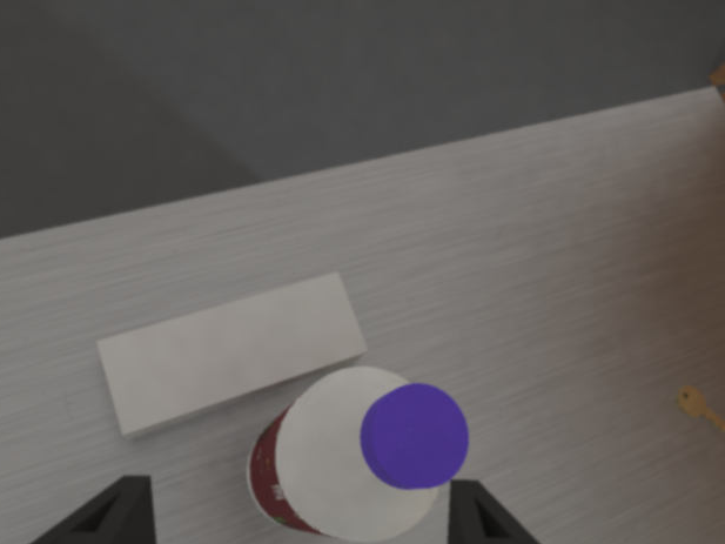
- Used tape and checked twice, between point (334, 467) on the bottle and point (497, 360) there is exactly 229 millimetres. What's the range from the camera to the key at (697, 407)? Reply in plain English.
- 442 millimetres.
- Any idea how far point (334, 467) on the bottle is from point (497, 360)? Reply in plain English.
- According to the information above, 229 millimetres.
